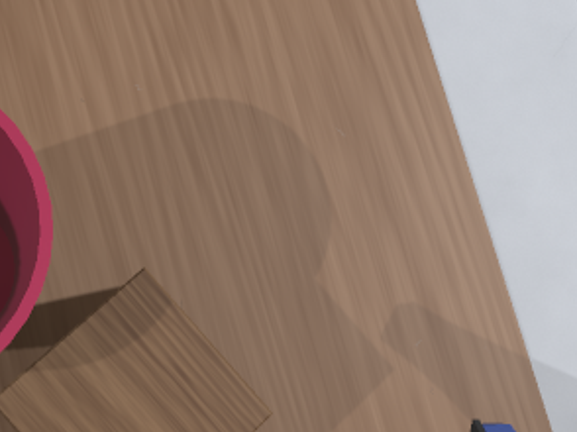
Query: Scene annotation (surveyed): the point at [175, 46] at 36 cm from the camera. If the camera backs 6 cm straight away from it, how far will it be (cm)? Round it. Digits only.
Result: 42
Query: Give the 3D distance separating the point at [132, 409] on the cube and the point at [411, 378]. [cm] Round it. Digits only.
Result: 14
